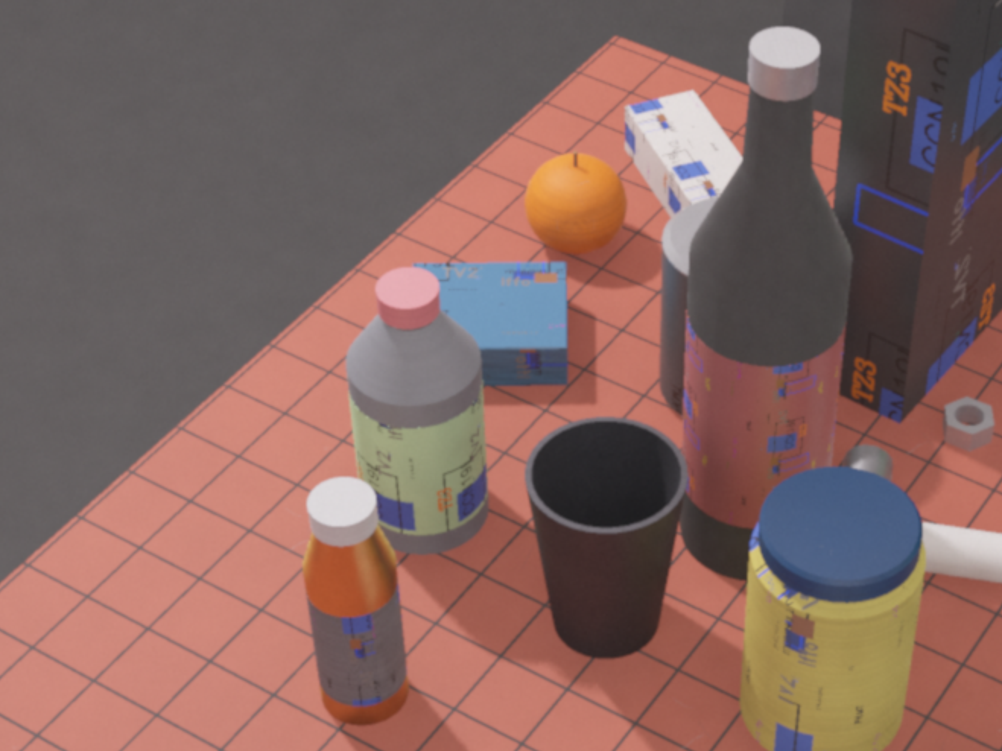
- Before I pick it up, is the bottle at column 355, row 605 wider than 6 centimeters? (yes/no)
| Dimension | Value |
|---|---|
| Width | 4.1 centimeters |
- no
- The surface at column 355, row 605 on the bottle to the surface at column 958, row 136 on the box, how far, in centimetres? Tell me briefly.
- I get 37.9 centimeters.
